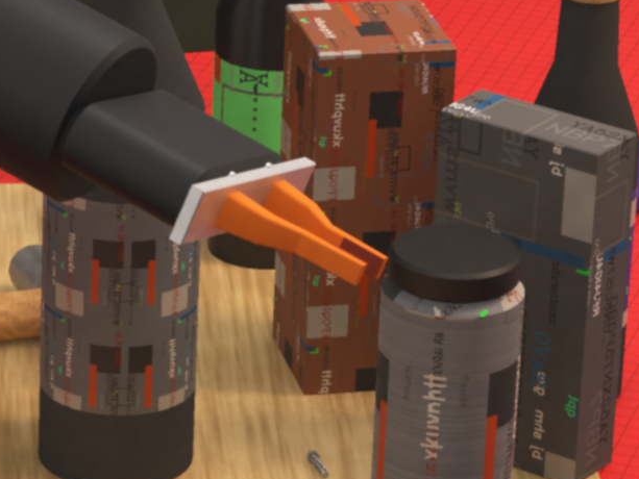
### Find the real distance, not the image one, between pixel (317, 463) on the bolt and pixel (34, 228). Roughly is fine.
32 cm

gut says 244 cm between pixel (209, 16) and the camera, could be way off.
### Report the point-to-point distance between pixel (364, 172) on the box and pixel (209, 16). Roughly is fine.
27 cm

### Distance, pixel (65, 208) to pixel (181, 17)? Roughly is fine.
37 cm

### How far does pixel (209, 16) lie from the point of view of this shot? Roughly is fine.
238 cm

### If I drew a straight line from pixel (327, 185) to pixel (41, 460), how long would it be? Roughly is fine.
20 cm

